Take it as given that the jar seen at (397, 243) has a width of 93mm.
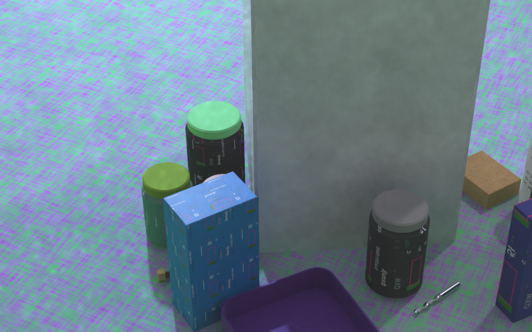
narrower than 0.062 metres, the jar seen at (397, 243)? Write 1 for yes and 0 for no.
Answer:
0
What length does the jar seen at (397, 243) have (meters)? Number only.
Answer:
0.179
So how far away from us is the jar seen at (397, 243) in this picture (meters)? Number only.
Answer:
1.568
